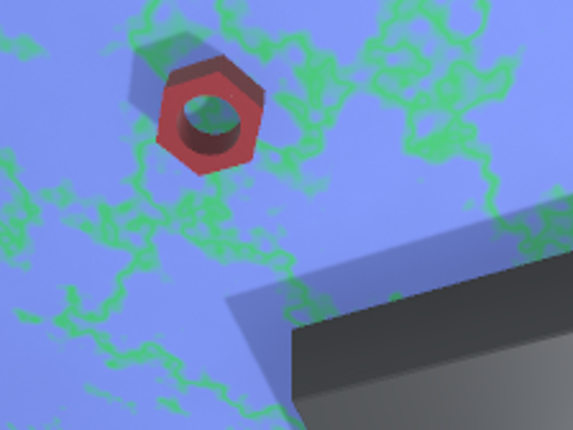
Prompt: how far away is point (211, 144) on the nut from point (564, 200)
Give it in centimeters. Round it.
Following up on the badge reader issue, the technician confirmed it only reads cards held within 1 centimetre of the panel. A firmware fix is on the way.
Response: 10

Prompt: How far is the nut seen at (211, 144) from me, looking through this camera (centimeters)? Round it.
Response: 20

